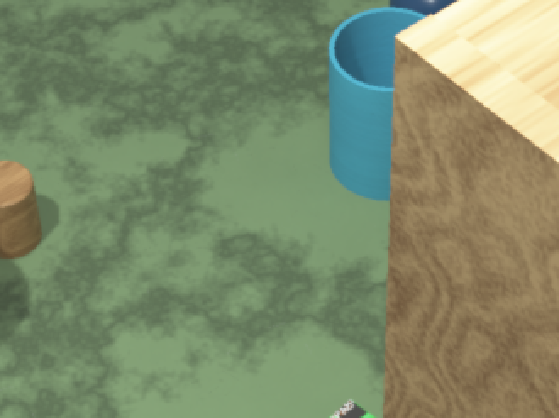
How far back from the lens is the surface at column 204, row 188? 1.218 meters
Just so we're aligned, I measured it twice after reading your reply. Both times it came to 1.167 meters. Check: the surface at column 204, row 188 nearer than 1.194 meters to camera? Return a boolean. True
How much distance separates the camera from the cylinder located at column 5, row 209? 1.1 meters
